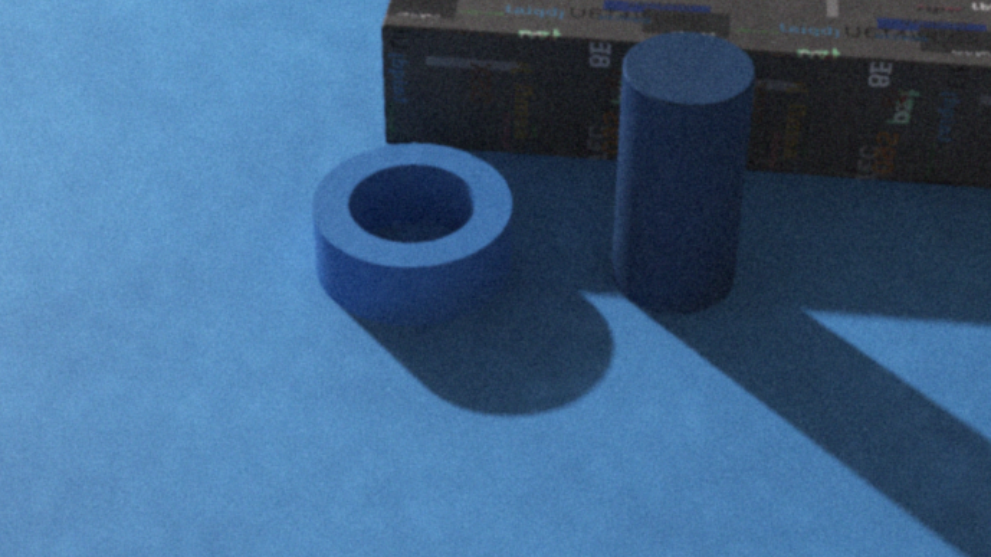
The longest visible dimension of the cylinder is 6.9 cm.
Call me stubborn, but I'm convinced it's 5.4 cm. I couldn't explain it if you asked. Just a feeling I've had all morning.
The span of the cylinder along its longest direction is 6.9 cm.
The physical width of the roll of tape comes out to 4.8 cm.
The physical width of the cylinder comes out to 3 cm.
